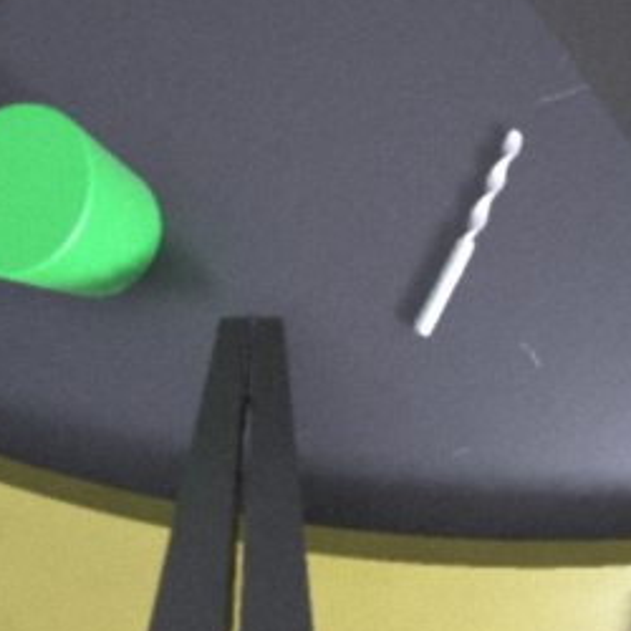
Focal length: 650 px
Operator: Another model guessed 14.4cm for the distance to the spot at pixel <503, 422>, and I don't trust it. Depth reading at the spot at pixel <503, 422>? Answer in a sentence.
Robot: The camera is 18cm from the spot at pixel <503, 422>.
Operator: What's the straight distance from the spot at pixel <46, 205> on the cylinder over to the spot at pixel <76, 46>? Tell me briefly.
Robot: Just about 8.9cm.
